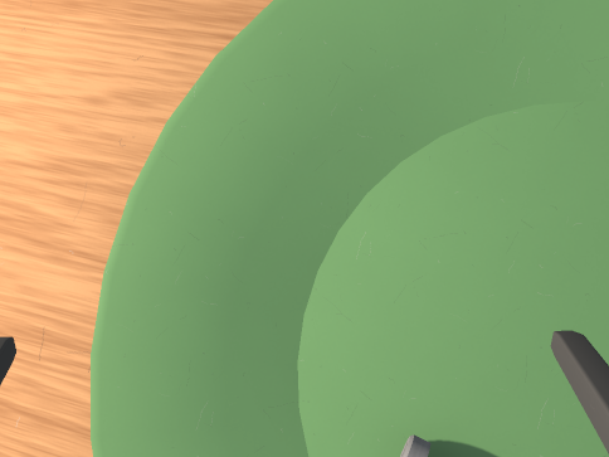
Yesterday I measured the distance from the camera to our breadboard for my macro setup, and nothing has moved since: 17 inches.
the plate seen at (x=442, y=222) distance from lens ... 7 inches
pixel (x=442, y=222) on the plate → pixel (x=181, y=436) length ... 4 inches
